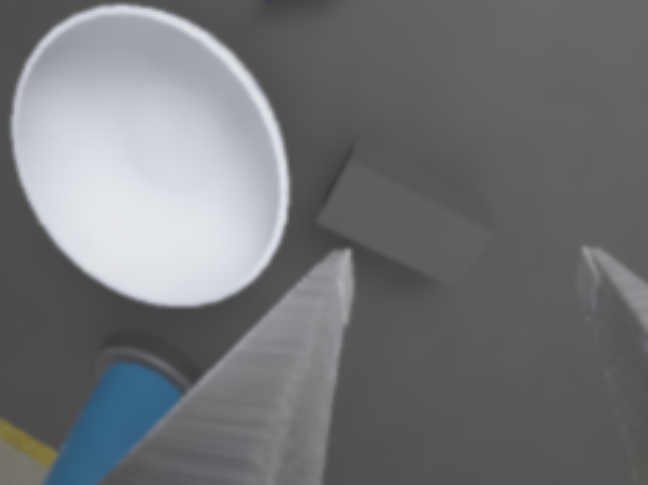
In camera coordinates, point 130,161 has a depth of 284 mm.
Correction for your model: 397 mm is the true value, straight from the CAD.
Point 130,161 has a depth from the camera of 397 mm.
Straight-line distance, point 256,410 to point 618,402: 111 mm.
